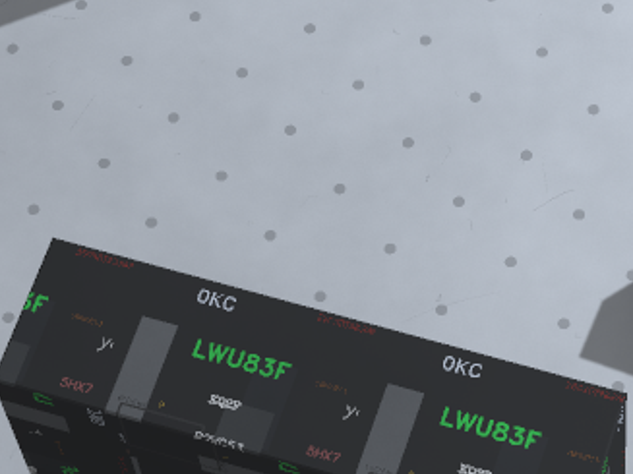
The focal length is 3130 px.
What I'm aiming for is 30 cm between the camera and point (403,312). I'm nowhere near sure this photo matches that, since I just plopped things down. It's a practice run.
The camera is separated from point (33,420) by 105.7 cm.
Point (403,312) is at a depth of 137.8 cm.
